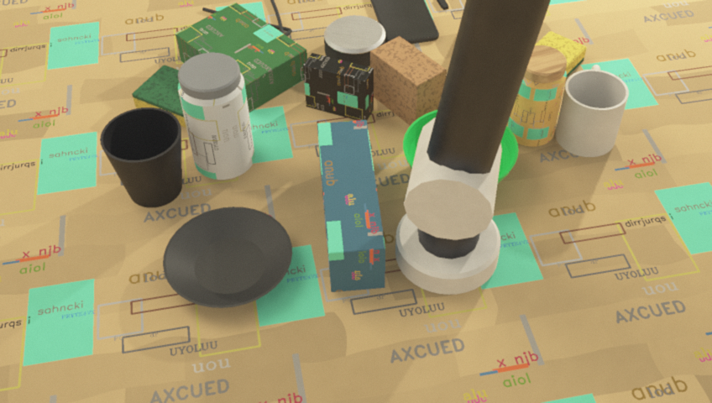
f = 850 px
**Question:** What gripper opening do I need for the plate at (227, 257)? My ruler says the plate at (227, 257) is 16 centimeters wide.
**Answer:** 16 centimeters.

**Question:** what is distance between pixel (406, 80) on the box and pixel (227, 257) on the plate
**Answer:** Around 35.4 centimeters.

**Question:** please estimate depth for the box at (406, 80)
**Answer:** Around 119.8 centimeters.

